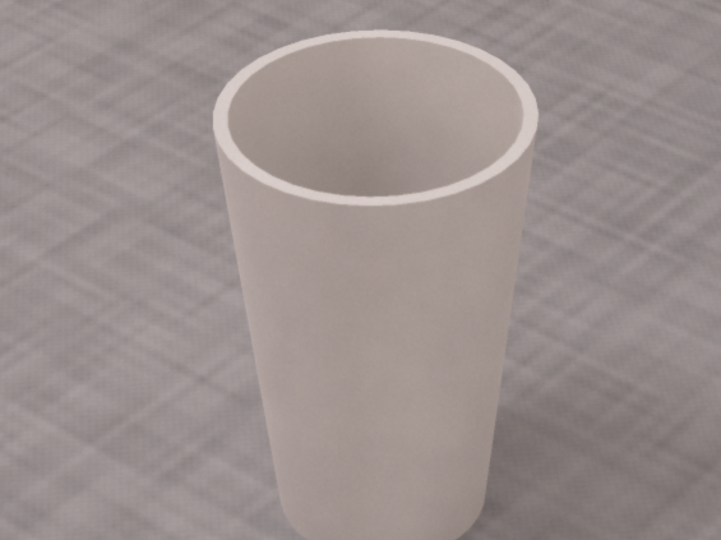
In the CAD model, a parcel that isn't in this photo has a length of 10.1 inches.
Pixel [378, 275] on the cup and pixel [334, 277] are 0.4 inches apart.
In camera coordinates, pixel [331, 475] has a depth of 22.1 inches.
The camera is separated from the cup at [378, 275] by 20.5 inches.
